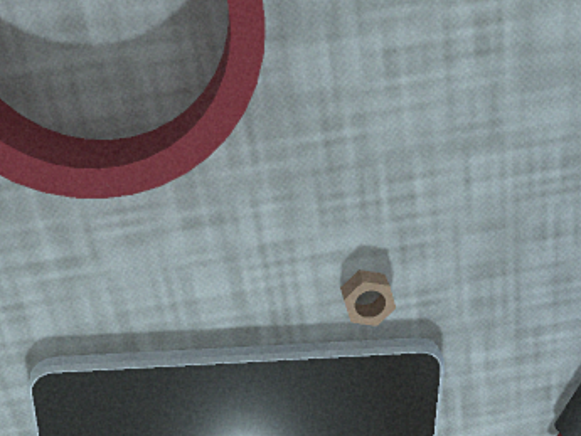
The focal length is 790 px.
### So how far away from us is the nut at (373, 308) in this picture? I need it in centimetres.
27

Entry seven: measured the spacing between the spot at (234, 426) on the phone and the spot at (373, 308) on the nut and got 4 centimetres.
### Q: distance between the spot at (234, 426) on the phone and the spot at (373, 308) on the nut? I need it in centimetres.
4

